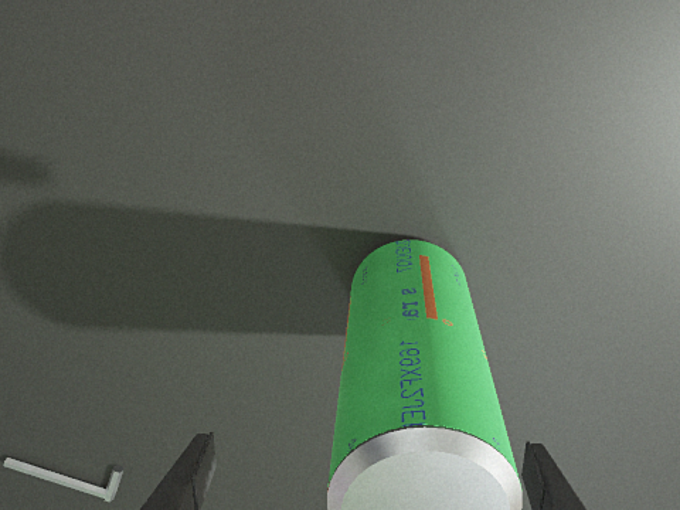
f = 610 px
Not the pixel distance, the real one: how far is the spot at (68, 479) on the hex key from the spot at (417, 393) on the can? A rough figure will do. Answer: 10 in.
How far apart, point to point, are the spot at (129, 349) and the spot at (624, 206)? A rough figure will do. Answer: 10 in.
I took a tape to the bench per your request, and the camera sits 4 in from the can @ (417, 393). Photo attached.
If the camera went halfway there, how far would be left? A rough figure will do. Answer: 2 in.
